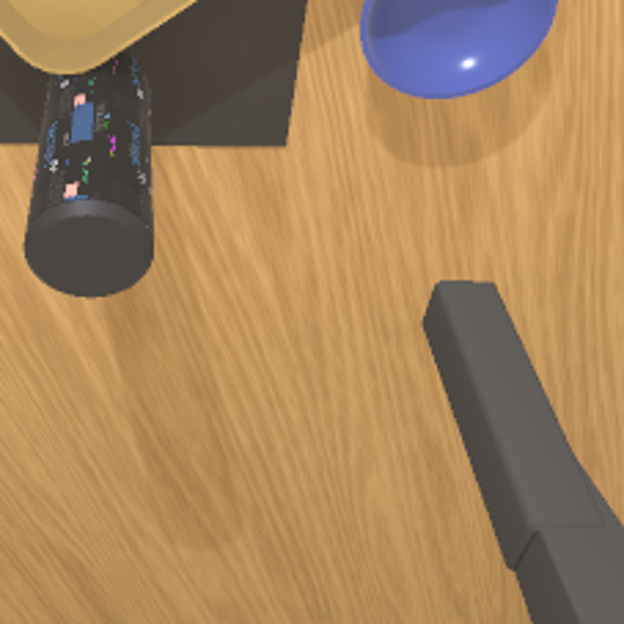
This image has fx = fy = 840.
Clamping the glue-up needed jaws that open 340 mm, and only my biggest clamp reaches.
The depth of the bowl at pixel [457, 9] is 423 mm.
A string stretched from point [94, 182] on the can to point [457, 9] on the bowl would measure 212 mm.
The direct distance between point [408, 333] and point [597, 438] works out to 197 mm.
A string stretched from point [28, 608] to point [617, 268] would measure 581 mm.
